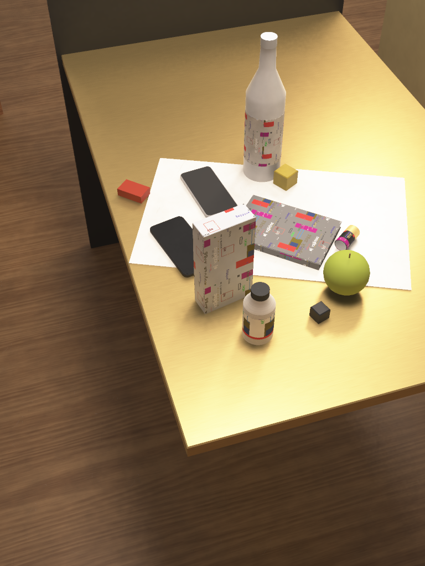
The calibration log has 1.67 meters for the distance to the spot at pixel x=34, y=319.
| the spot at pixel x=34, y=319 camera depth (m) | 1.67 |
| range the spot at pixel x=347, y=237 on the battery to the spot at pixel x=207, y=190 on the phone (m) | 0.23 |
